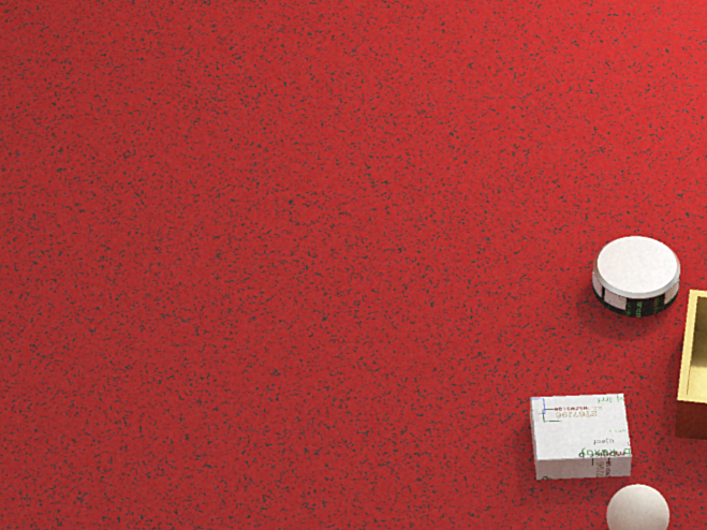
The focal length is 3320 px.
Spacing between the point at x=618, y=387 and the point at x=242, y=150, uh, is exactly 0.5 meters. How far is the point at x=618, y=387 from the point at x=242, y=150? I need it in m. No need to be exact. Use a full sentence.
Between the point at x=618, y=387 and the point at x=242, y=150, the distance is 0.5 meters.
